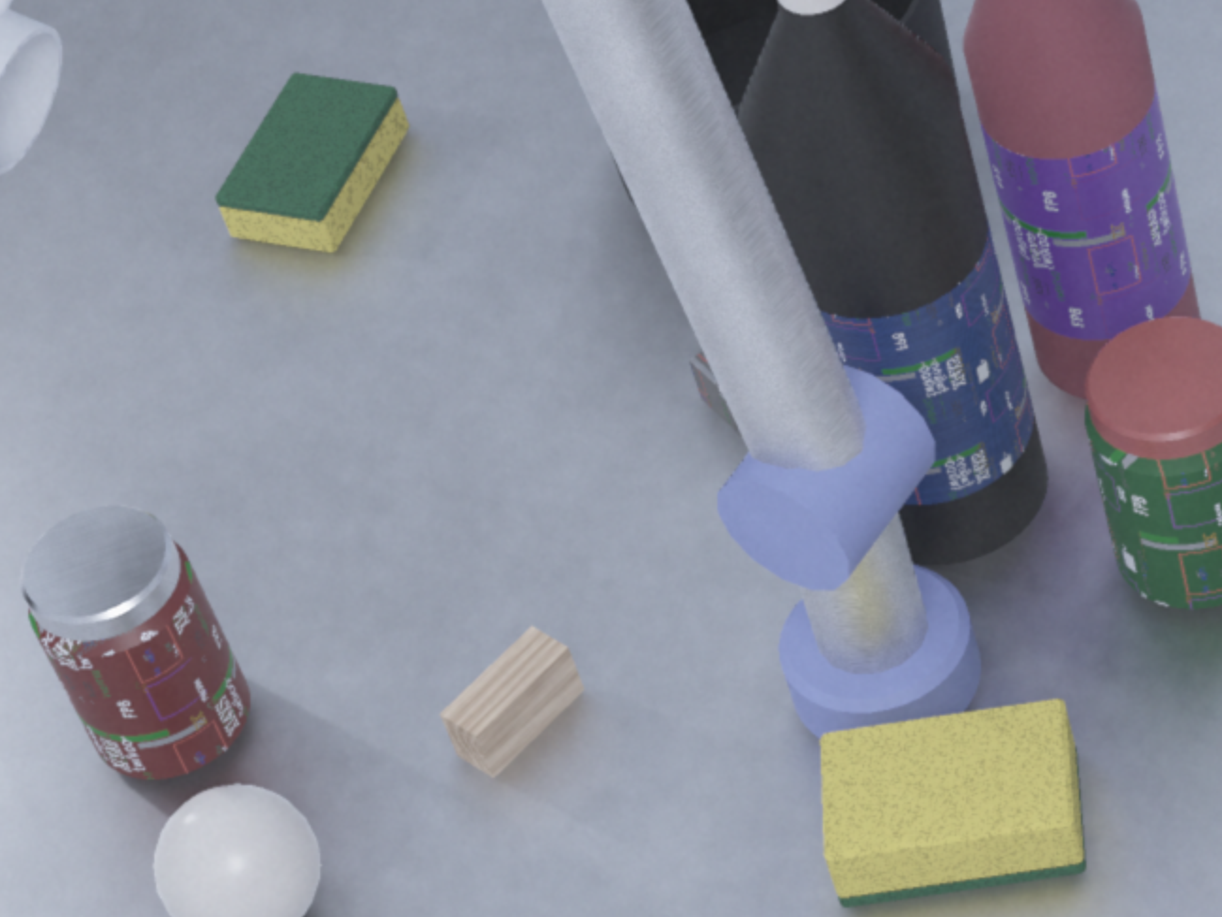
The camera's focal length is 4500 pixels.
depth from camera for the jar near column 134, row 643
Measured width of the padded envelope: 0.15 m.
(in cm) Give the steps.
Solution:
Real size ≈ 6.8 cm
Opposite edges: (59, 679), (209, 604)
Apparent size = sqrt((209 - 59)^2 + (679 - 604)^2) = 168 px
Distance = focal length * real size / apparent size = 4500 * 6.8 / 168 = 182.1 cm
